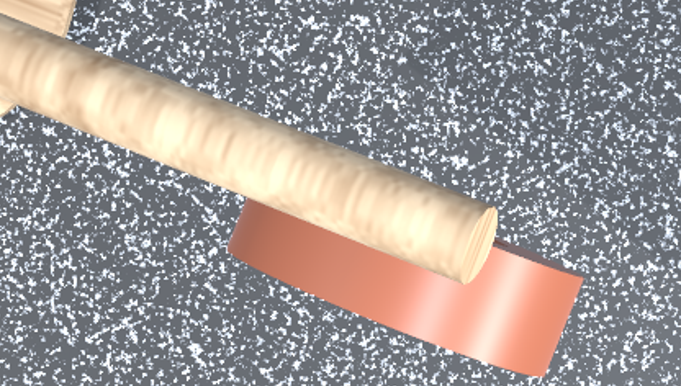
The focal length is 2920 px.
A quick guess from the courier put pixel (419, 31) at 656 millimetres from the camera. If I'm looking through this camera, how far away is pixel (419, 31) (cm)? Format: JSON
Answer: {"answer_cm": 87.7}
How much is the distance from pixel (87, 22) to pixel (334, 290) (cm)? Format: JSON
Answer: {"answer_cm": 40.2}
